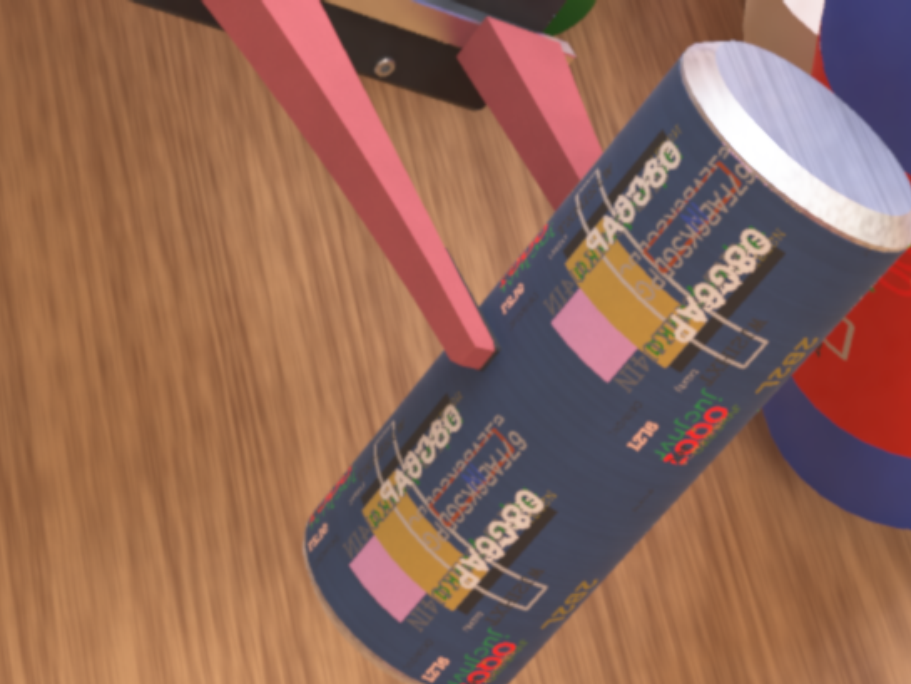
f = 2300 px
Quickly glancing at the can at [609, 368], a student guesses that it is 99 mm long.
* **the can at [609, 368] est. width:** 51 mm
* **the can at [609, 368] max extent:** 139 mm
